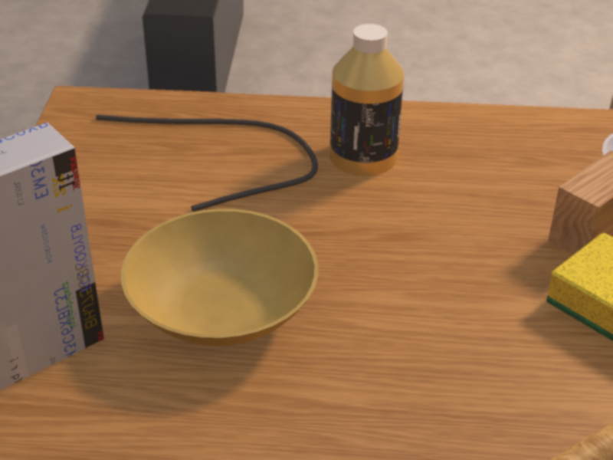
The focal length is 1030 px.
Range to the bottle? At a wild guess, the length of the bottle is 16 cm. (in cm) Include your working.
True size: about 14.0 cm
Endpoints: (360, 174), (372, 24)
Apparent size = sqrt((372 - 360)^2 + (174 - 24)^2) = 150 px
Distance from the camera = focal length * true size / apparent size = 1030 * 14.0 / 150 = 96.1 cm
